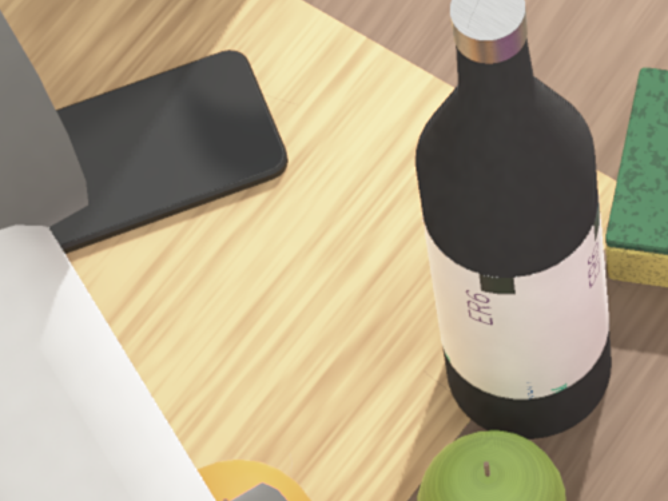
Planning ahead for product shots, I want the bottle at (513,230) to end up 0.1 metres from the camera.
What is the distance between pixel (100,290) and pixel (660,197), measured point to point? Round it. roughly 0.3 metres
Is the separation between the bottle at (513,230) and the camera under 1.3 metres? no
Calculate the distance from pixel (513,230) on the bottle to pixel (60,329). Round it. roughly 0.5 metres
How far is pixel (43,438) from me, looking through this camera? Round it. roughly 1.3 metres
